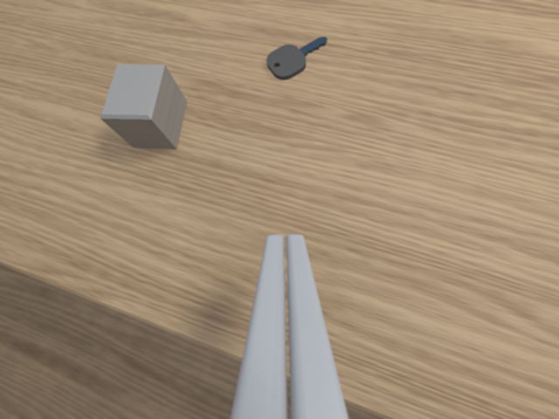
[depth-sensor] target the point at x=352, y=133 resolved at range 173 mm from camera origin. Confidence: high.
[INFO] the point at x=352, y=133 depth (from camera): 173 mm
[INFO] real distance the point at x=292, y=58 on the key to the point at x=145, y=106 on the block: 97 mm
